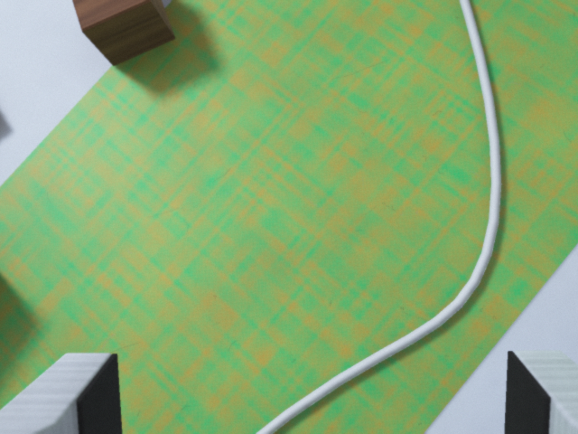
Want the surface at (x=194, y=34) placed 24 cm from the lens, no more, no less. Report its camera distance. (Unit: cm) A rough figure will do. 31
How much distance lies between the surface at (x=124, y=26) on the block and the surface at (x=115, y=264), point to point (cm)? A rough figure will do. 10
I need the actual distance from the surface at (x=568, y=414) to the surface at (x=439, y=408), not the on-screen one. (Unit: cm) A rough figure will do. 15
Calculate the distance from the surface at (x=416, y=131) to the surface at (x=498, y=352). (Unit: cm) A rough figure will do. 9
